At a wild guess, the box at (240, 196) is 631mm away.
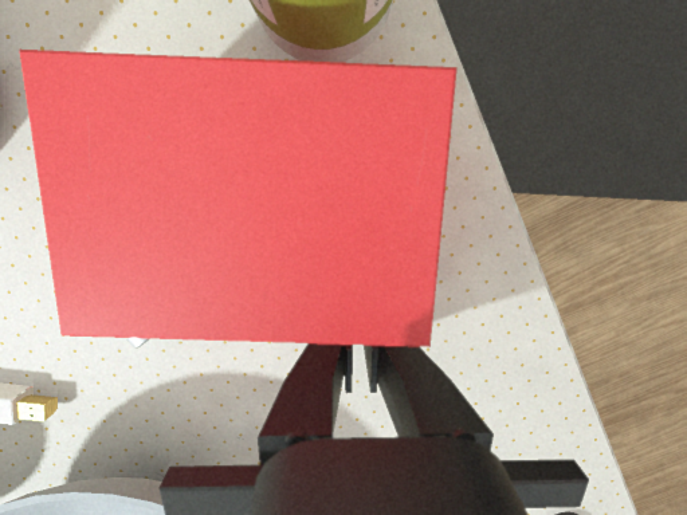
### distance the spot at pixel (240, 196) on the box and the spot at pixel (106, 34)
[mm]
About 105mm.

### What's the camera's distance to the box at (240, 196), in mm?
78mm, roughly.

